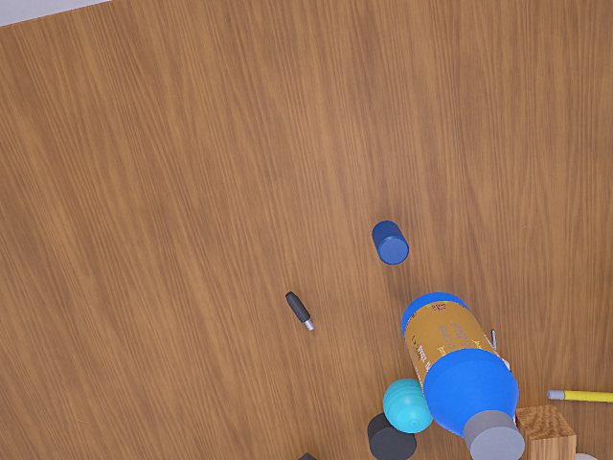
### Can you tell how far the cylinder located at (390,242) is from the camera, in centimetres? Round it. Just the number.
31

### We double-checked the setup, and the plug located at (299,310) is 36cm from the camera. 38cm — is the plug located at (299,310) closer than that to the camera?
yes

